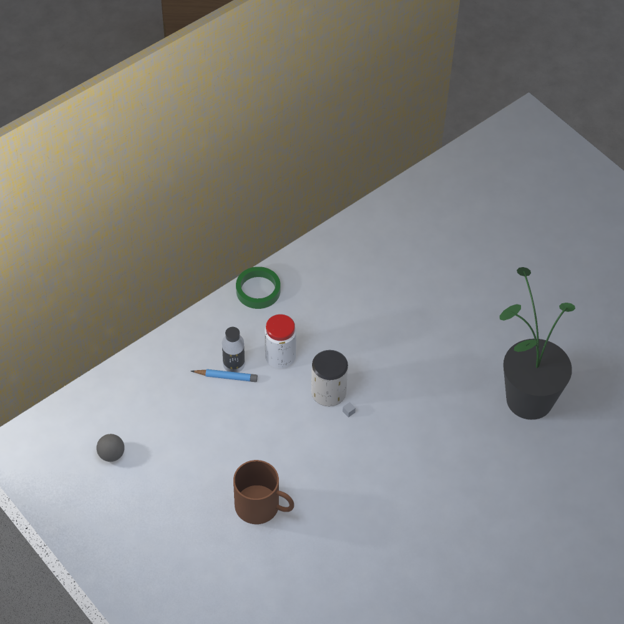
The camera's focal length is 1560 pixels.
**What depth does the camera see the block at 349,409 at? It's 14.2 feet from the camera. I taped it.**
14.2 feet.

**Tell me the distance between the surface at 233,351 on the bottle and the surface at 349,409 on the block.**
1.2 feet

